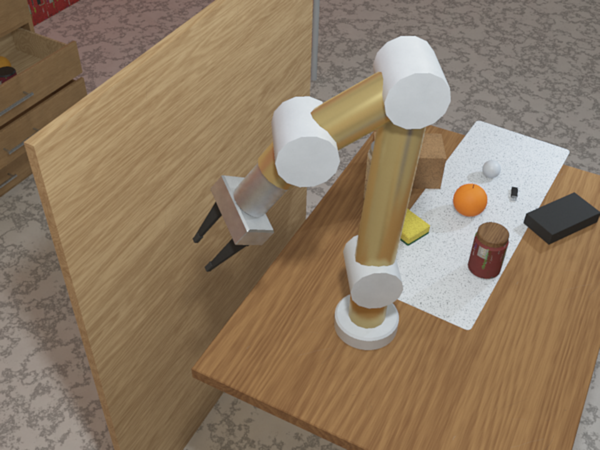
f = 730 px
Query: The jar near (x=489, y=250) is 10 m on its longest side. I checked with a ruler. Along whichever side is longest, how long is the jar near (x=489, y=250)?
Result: That 10 m doesn't fit this picture. I'd estimate 0.12 m.
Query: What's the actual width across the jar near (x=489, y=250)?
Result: 0.07 m
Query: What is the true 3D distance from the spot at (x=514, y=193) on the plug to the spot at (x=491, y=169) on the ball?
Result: Roughly 0.08 m in a straight line.
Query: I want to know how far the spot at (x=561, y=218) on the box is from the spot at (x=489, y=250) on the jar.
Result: Roughly 0.26 m in a straight line.
